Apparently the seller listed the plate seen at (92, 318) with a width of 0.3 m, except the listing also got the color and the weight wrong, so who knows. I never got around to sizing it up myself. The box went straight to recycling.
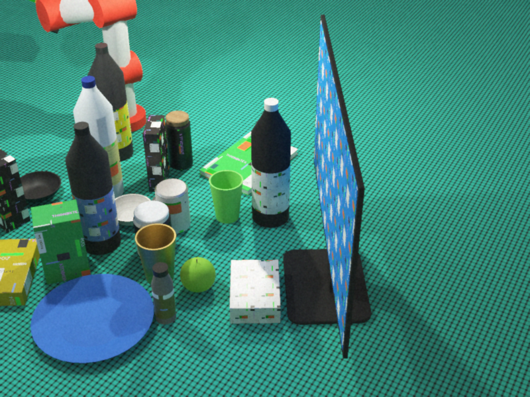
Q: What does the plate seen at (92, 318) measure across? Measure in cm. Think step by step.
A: Distance ≈ 150.0 cm
Edges: (33, 338), (151, 298)
Apparent size = sqrt((151 - 33)^2 + (338 - 298)^2) = 125 px
Focal length ≈ 750 px
Actual size = distance * apparent size / focal length = 150.0 * 125 / 750 = 25.0 cm
